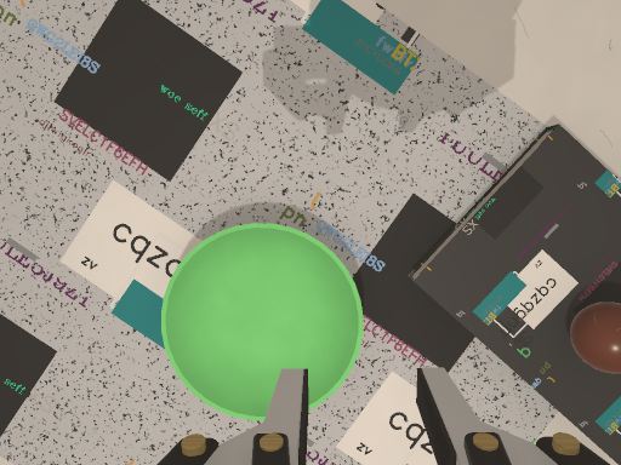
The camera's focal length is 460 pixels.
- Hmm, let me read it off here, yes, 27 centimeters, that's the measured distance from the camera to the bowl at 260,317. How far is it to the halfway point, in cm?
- 13.5 centimeters.
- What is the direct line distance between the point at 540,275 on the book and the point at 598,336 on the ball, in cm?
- Around 4.2 centimeters.
